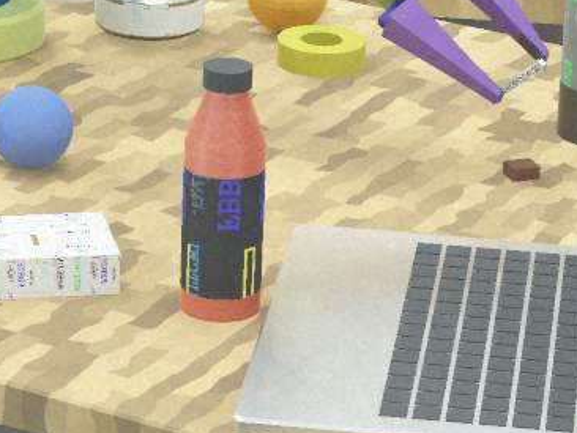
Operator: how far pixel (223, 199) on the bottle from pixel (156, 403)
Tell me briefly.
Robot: Straight-line distance, pixel (223, 199) on the bottle to pixel (156, 403): 15 centimetres.
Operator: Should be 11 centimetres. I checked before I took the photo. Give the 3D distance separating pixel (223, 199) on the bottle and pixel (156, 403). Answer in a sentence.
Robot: A straight line from pixel (223, 199) on the bottle to pixel (156, 403) would be 11 centimetres long.
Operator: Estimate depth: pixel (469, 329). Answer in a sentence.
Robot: Seen from the camera, pixel (469, 329) lies at a depth of 149 centimetres.
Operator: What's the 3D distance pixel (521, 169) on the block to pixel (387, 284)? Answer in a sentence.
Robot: The vector from pixel (521, 169) on the block to pixel (387, 284) has a length of 18 centimetres.
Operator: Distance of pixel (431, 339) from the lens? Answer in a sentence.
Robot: Seen from the camera, pixel (431, 339) lies at a depth of 148 centimetres.
